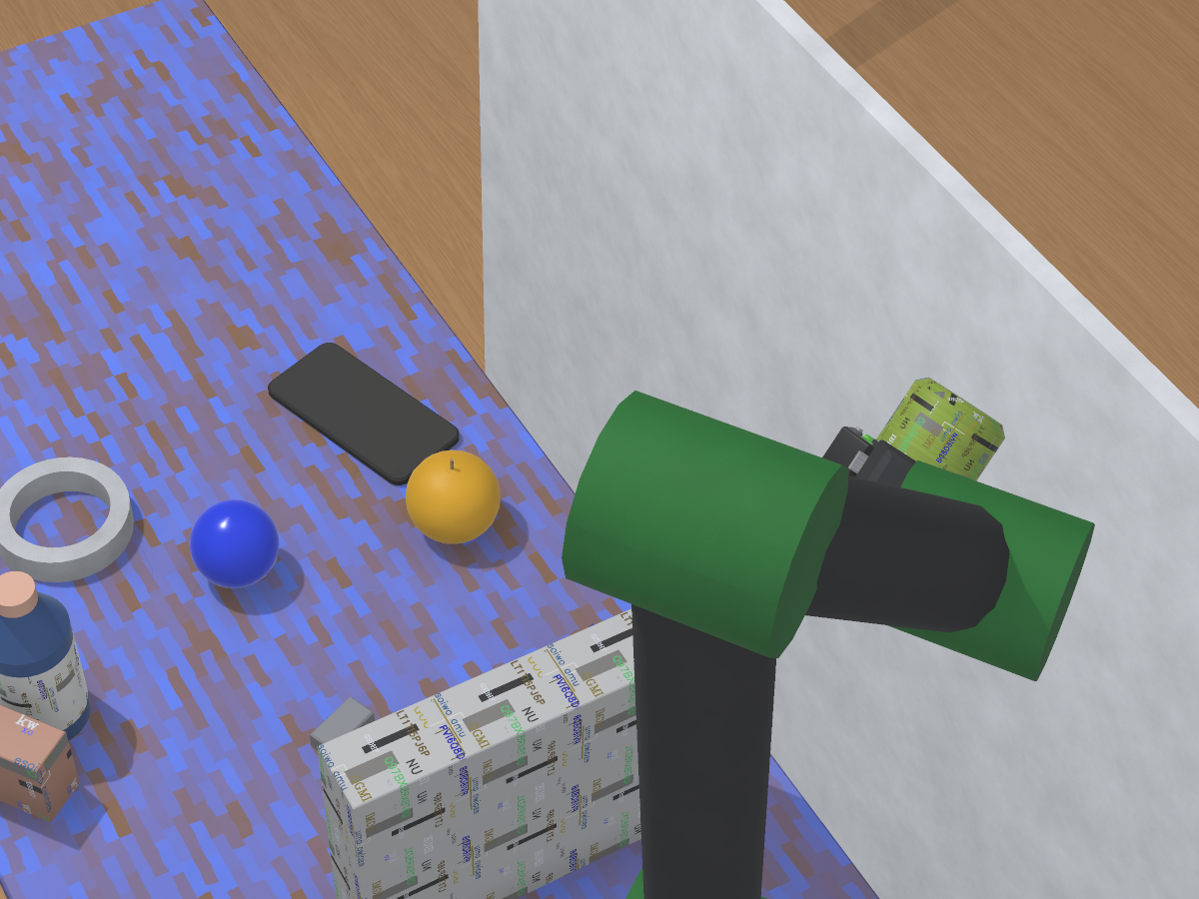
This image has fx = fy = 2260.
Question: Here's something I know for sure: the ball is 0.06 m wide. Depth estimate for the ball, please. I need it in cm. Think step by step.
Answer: Actual size ≈ 6.0 cm (from the question)
Endpoints: (190, 543), (279, 543)
Size in pixels = 279 - 190 = 89 px
Depth = focal length * actual size / size in pixels = 2260 * 6.0 / 89 = 152.4 cm
